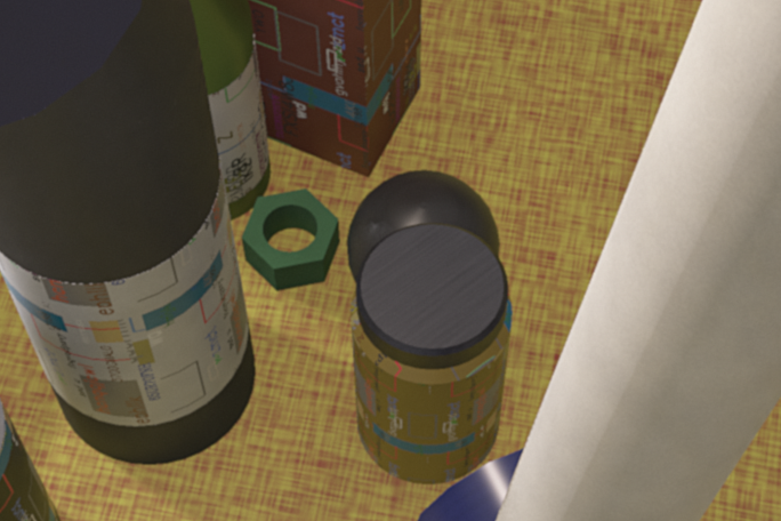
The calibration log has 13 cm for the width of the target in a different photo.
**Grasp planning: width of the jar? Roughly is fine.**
around 6 cm

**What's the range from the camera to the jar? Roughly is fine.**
around 59 cm

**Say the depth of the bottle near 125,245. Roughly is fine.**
around 54 cm

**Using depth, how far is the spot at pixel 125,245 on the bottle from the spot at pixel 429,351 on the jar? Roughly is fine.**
around 12 cm

